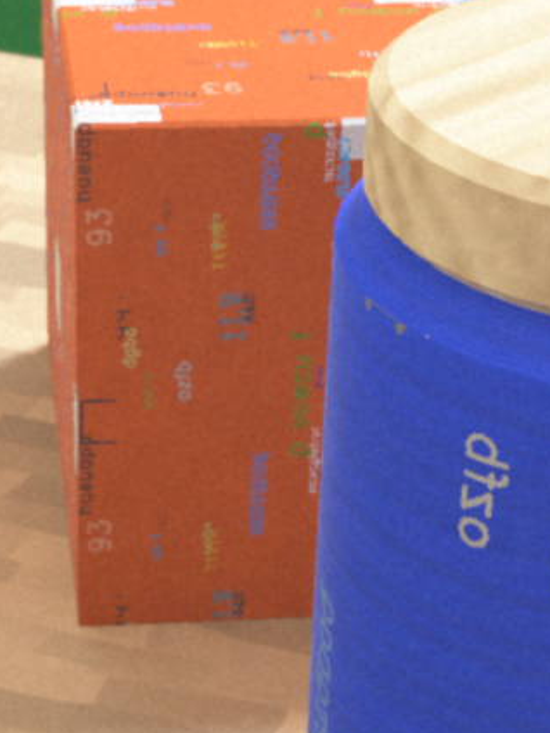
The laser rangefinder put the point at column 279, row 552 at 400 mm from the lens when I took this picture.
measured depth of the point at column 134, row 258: 371 mm
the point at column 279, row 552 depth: 400 mm
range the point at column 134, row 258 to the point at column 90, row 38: 40 mm
